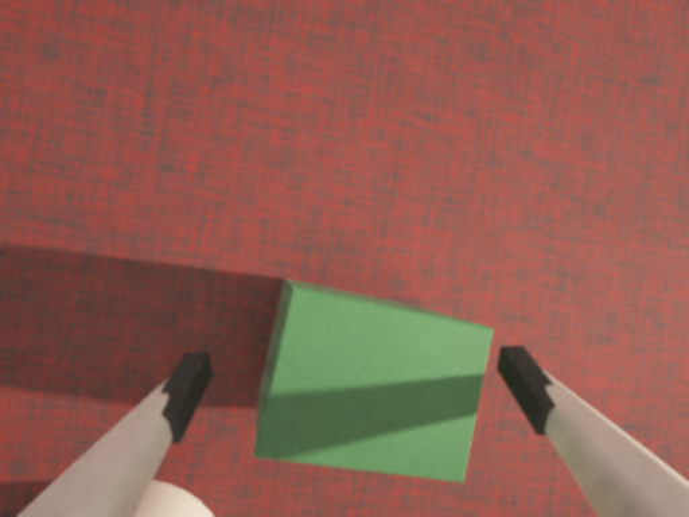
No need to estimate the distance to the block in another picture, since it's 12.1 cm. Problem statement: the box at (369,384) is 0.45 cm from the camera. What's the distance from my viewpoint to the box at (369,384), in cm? I think there's been a mix-up: it looks like 11.8 cm, not 0.45 cm.
